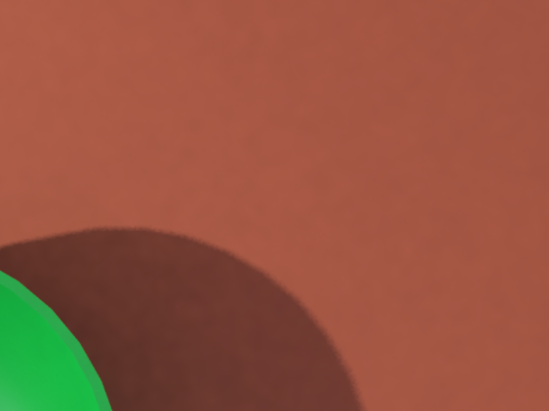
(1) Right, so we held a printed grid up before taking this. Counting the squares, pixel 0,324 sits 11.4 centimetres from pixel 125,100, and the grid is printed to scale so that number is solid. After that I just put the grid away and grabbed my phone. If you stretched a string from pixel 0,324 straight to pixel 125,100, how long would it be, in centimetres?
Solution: 11.4
